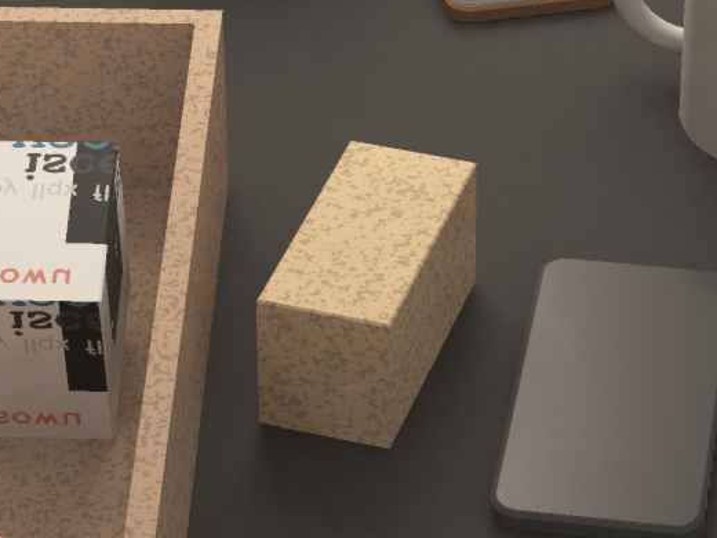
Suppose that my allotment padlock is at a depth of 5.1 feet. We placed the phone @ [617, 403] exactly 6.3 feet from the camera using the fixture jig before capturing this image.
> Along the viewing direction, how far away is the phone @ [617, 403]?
6.3 feet
